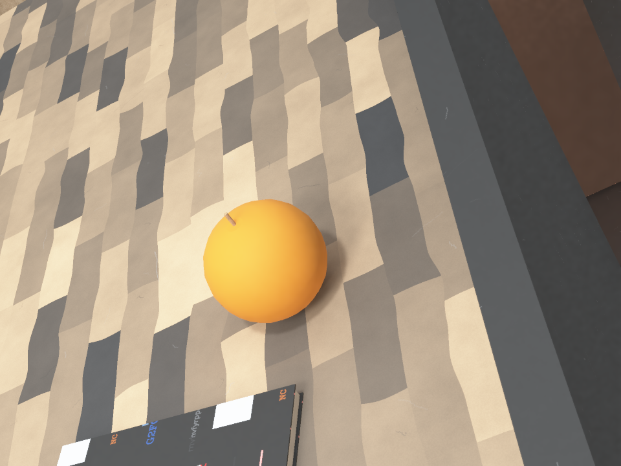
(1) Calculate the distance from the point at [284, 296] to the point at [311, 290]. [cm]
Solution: 2
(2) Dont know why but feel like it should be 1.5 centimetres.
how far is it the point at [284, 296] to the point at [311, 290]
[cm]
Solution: 2
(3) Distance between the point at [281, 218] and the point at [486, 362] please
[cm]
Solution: 15.3
